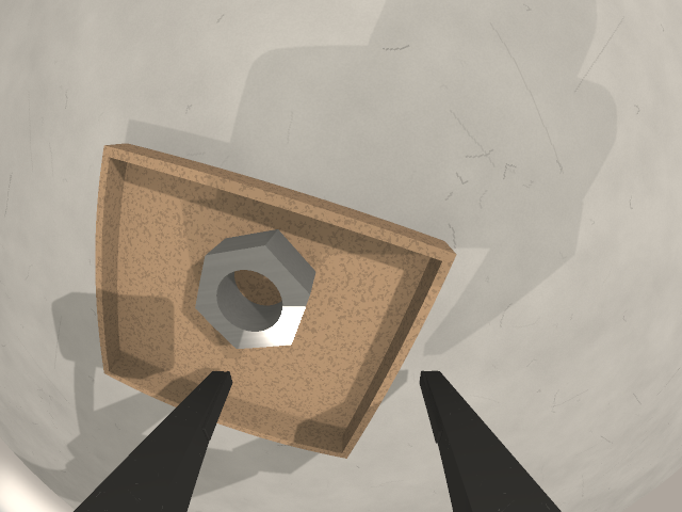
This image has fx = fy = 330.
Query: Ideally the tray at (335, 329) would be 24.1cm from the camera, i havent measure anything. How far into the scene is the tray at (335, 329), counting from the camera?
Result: Approximately 13.7cm.
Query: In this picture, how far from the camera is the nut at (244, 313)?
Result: Approximately 12.4cm.
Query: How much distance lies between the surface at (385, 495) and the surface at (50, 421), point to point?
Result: Approximately 30.5cm.
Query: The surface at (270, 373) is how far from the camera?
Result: Approximately 14.6cm.
